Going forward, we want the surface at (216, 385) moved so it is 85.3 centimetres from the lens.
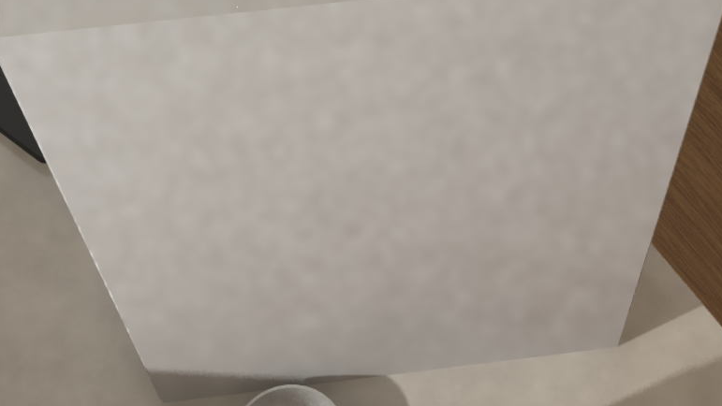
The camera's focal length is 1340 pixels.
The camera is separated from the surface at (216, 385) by 125.3 centimetres.
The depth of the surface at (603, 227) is 105.9 centimetres.
